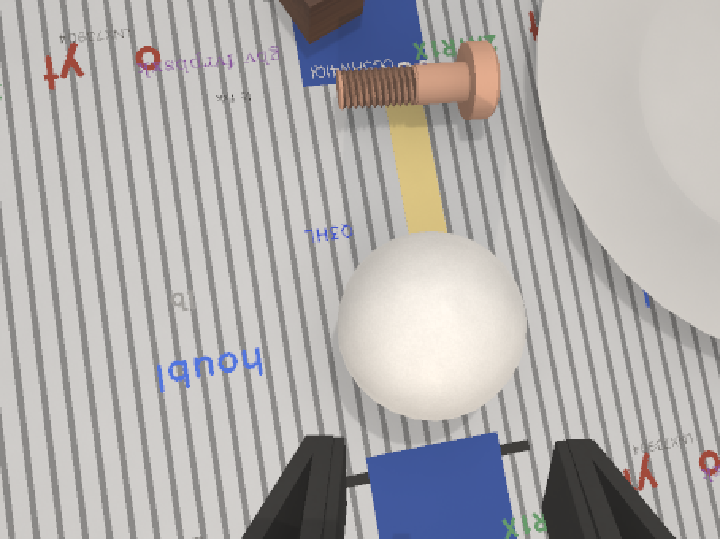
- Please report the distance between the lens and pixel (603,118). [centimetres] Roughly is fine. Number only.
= 27
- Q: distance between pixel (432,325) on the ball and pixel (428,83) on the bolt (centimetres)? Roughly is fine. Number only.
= 11
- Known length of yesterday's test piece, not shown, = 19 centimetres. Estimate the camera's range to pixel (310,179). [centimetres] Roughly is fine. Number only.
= 26
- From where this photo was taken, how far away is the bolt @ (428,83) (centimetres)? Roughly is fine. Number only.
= 25
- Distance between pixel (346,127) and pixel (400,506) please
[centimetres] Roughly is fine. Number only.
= 16
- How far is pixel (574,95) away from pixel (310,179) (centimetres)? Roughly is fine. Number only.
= 12
